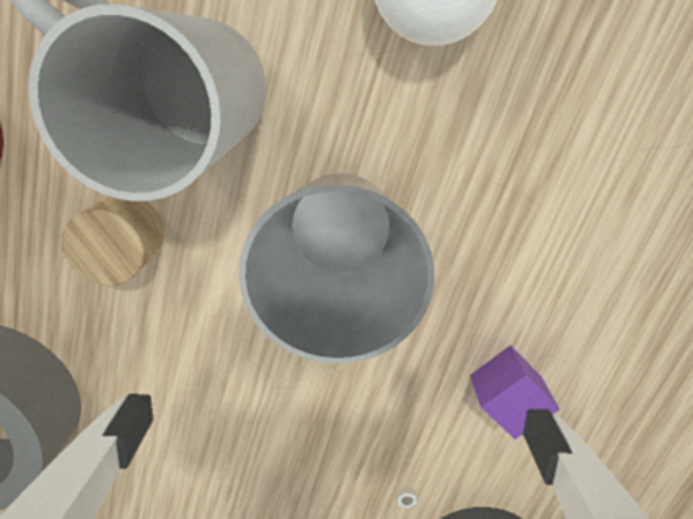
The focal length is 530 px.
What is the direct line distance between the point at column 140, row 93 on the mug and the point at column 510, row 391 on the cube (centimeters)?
25.8 cm.
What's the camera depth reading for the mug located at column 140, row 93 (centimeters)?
26.9 cm.
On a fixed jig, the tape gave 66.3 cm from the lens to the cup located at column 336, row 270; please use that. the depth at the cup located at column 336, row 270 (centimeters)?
66.3 cm.
